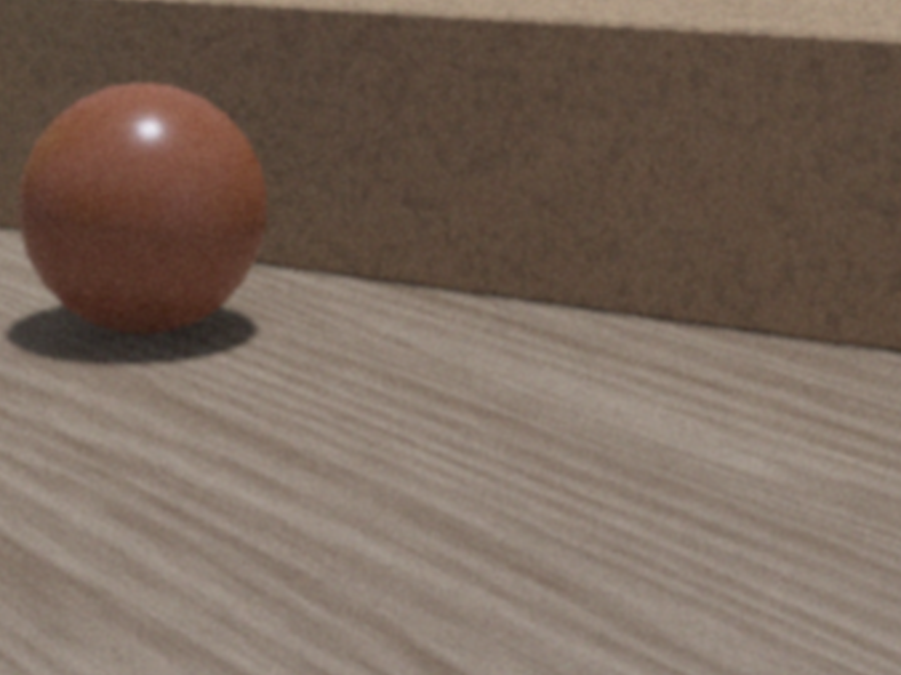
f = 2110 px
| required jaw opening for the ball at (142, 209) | 3.8 cm |
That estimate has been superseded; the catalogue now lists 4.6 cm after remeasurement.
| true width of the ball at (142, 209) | 4.6 cm |
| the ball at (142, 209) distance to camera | 38.3 cm |
